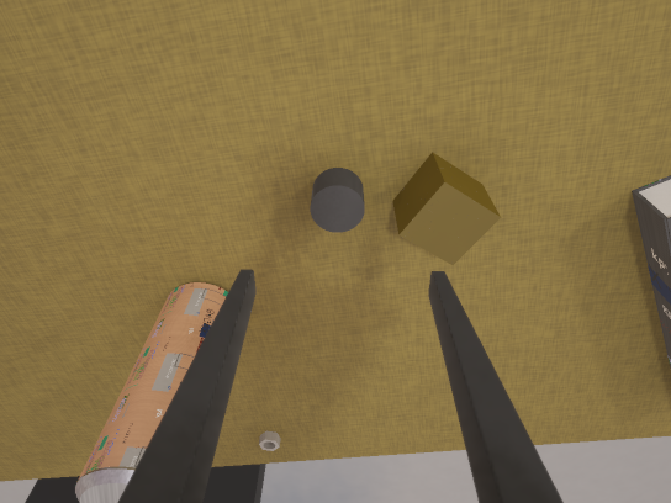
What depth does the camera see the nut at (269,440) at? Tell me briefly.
15.5 inches, roughly.
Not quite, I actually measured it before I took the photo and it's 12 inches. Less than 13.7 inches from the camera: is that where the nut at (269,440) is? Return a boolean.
True
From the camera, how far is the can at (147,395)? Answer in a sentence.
That's 6.9 inches.
